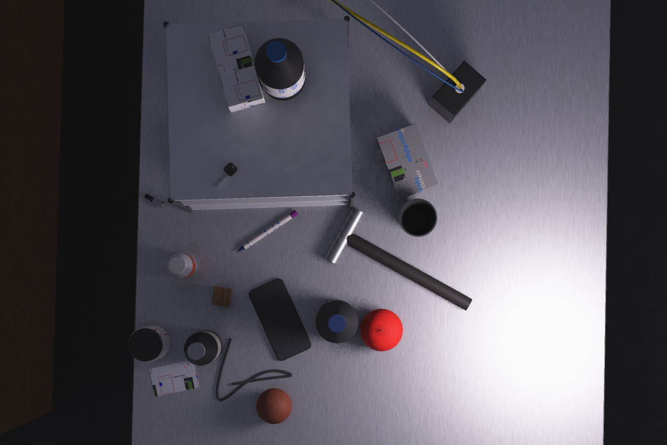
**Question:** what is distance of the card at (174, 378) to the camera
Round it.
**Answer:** Roughly 2.9 m.

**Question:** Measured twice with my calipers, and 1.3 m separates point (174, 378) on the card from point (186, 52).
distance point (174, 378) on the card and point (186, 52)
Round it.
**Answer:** 1.3 m.

